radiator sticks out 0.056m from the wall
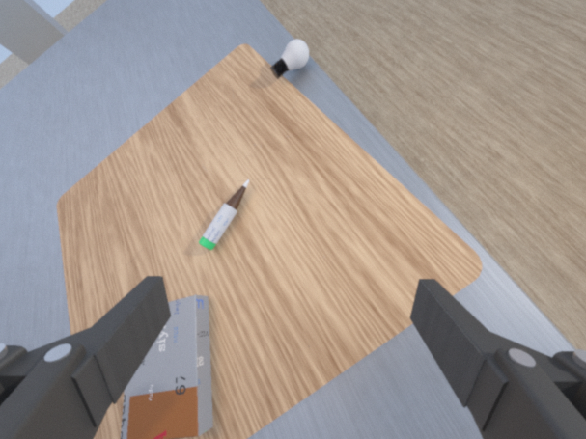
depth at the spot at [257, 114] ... 0.322m.
